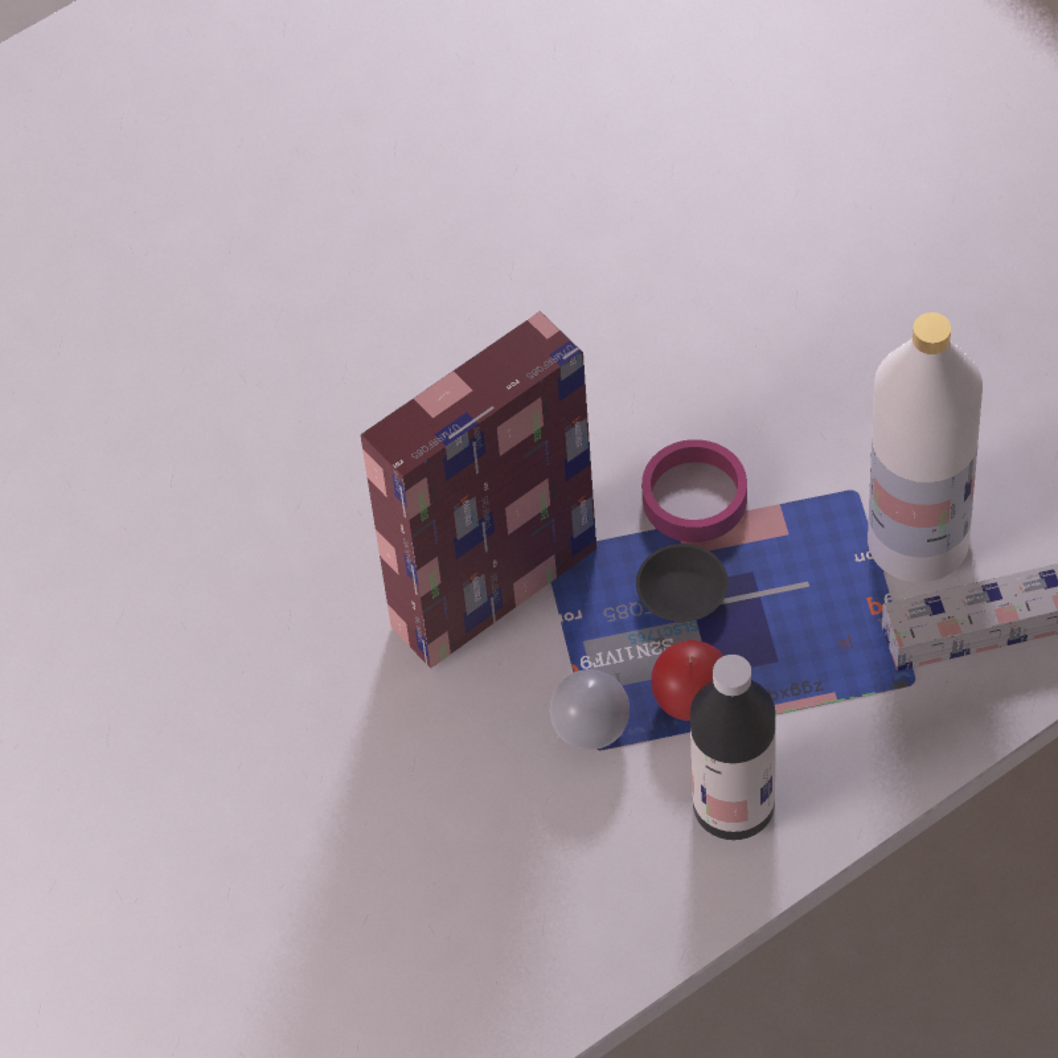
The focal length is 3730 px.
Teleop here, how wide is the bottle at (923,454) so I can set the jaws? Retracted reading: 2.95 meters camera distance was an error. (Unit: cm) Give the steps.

Depth ≈ 306.3 cm
Endpoints: (872, 444), (976, 450)
Span in the image = √((976 − 872)² + (450 − 444)²) = 104 px
Physical span = depth × span in the image ÷ focal length = 306.3 × 104 ÷ 3730 = 8.5 cm
